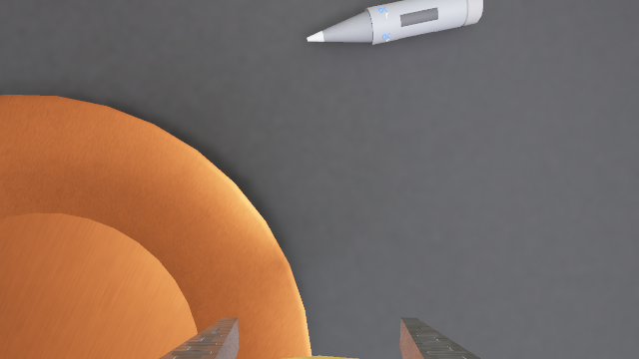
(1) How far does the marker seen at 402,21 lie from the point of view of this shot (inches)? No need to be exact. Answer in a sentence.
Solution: I'd estimate 7 inches.
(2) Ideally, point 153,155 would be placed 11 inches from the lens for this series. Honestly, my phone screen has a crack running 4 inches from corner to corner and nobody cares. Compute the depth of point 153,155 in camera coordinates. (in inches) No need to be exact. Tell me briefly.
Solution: 7 inches or so.
